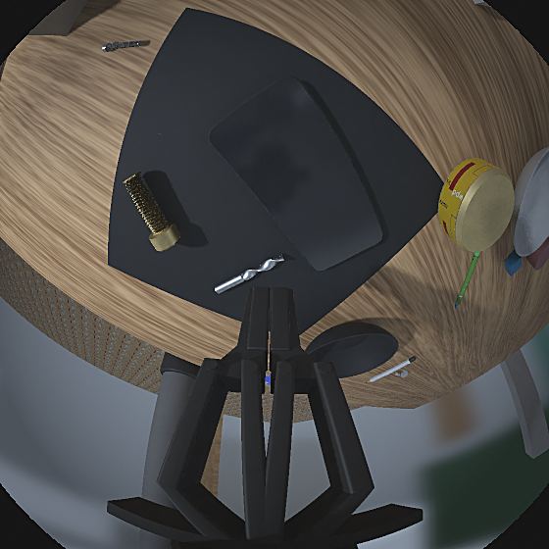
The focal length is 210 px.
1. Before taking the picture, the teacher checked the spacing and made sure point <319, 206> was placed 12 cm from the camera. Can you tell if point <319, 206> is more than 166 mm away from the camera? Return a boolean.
false
